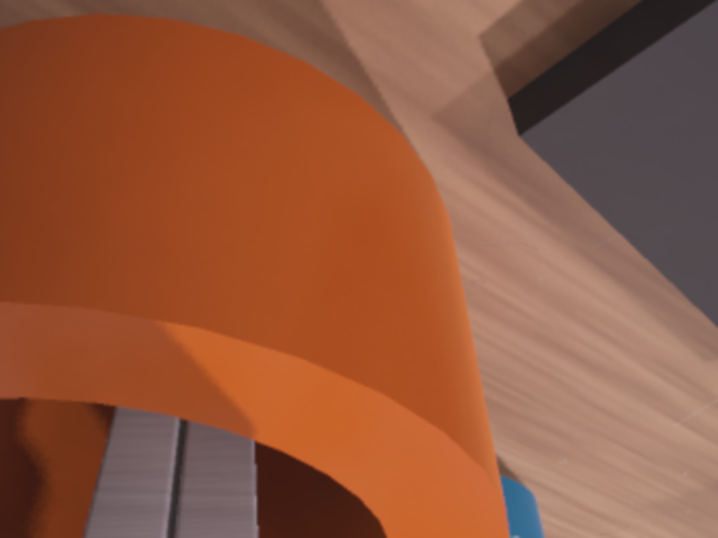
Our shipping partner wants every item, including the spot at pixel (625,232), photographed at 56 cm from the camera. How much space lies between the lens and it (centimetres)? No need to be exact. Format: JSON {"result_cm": 11}
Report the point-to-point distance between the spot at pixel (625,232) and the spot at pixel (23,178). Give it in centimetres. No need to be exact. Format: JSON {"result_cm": 8}
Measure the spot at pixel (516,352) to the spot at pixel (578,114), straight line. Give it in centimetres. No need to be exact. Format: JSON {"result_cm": 6}
